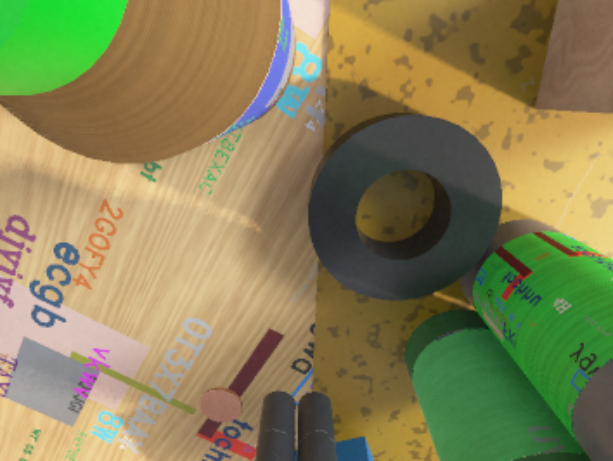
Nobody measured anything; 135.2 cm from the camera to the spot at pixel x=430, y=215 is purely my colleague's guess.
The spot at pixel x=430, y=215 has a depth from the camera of 15.3 cm.
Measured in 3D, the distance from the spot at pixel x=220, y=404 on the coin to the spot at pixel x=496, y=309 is 13.5 cm.
